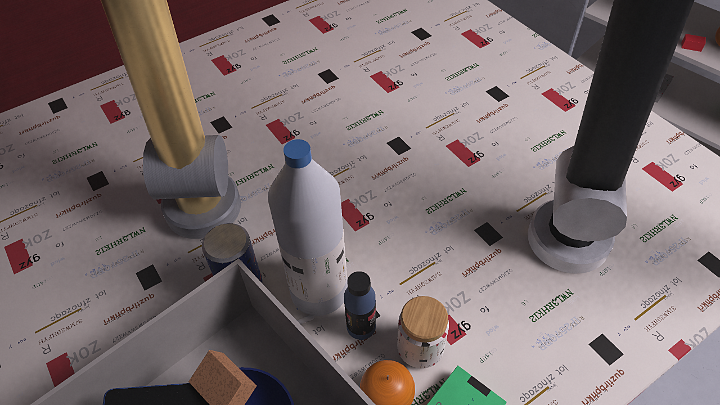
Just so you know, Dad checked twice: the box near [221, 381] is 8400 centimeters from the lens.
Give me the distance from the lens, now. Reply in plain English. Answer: I think there's been a mix-up: it looks like 68.3 centimeters, not 8400 centimeters.
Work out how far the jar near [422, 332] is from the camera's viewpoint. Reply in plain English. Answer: It's 74 centimeters away.
